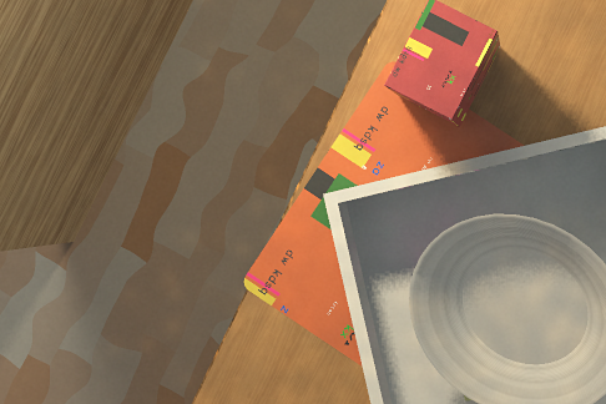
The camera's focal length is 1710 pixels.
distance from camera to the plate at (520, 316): 151 cm.
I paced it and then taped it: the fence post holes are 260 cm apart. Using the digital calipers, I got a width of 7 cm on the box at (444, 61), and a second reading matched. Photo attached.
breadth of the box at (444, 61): 7 cm.
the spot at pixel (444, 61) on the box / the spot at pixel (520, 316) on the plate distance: 24 cm.
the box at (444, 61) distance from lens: 140 cm.
